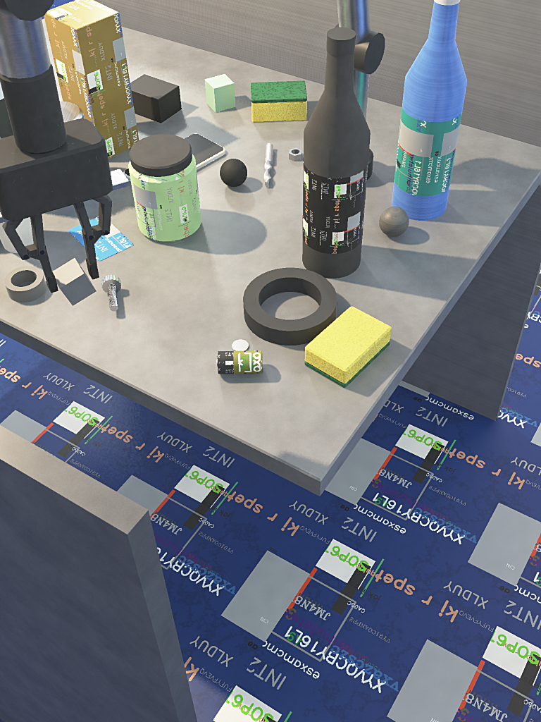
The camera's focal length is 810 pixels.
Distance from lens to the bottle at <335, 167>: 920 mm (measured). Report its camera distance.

920 mm

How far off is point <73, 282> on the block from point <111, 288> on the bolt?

About 229 mm

